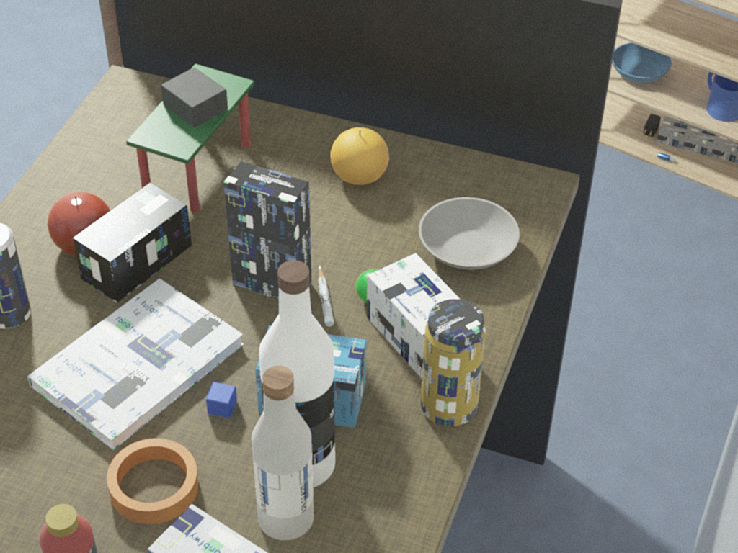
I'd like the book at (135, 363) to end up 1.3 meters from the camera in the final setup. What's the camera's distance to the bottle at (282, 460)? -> 1.37 meters
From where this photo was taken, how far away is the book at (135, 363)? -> 1.61 meters
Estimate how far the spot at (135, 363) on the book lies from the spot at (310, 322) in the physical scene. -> 0.33 meters
